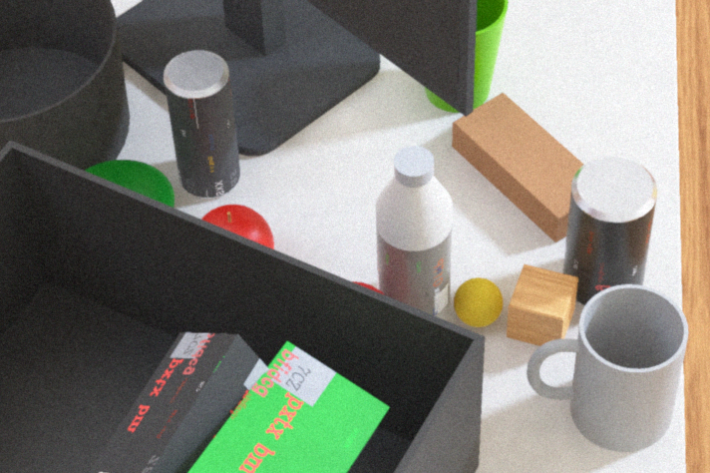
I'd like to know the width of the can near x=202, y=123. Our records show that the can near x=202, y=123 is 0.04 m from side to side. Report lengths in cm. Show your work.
Actual size = 4.0 cm (given)
No estimate is needed, so the answer is 4.0 cm.
